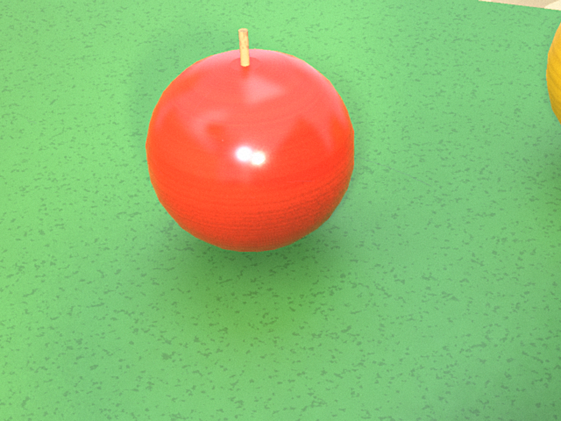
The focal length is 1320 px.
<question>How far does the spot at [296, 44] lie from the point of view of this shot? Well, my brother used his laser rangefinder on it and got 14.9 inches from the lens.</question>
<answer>14.9 inches</answer>
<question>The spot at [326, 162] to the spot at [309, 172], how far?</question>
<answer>0.2 inches</answer>
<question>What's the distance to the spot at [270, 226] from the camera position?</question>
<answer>10.8 inches</answer>
